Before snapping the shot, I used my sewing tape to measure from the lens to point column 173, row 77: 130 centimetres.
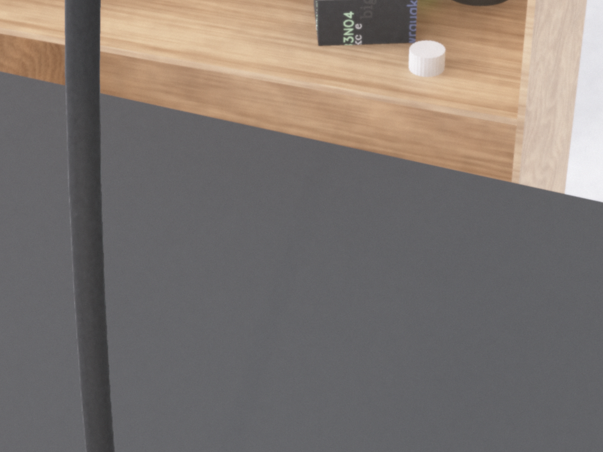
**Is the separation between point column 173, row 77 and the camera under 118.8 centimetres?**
no

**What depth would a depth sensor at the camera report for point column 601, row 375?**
57.2 centimetres

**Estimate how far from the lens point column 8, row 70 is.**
124.3 centimetres

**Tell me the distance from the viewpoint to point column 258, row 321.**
60.1 centimetres

